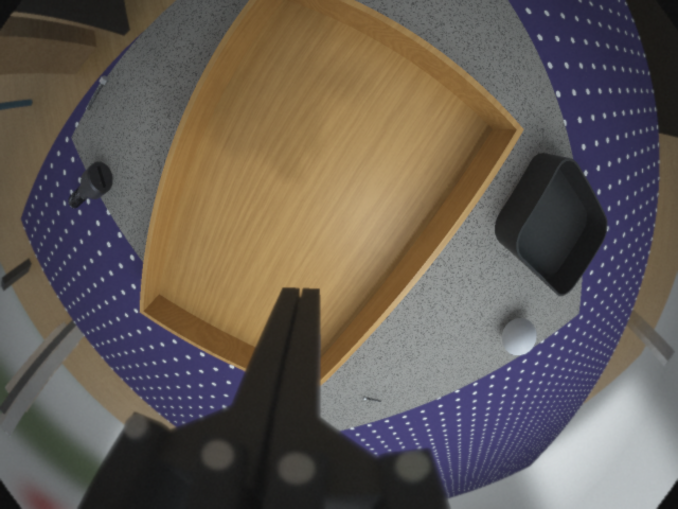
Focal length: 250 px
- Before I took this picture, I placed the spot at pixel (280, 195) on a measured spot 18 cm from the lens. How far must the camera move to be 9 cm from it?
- 9 cm
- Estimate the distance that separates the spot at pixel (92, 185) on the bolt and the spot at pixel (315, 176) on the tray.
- 20.4 cm
